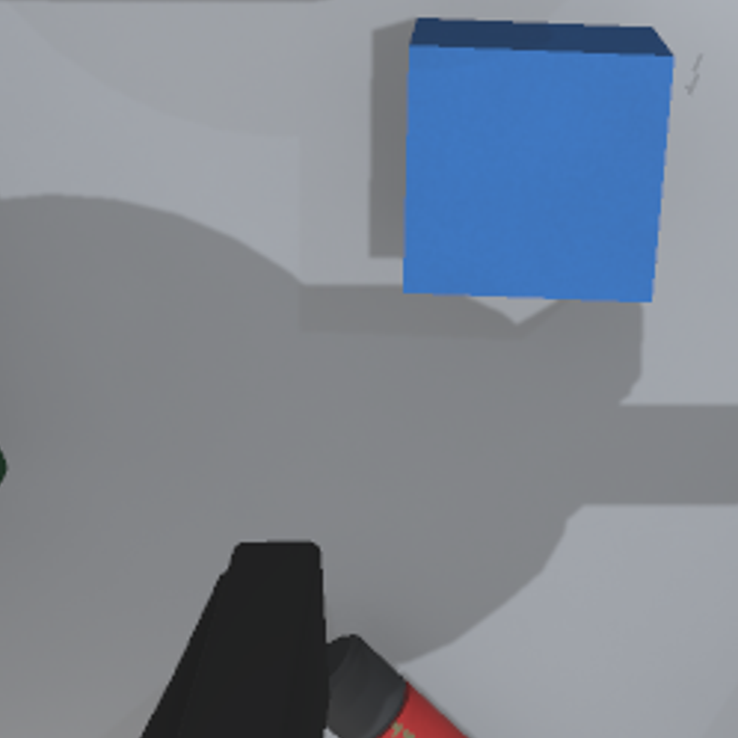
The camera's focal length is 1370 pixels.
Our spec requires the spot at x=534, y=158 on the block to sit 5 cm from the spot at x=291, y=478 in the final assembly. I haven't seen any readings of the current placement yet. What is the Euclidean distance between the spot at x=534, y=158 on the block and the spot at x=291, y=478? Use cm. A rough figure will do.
6 cm

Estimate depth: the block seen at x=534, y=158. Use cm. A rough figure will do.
Estimated at 14 cm.

